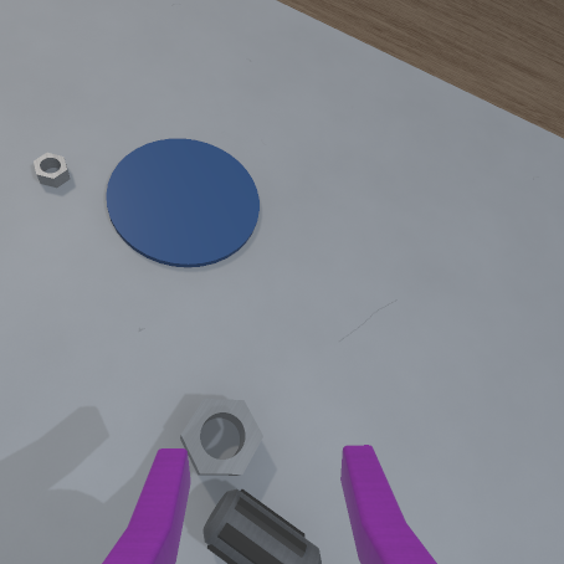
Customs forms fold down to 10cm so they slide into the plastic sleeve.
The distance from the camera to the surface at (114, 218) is 24cm.
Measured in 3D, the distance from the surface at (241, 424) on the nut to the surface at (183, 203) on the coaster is 13cm.
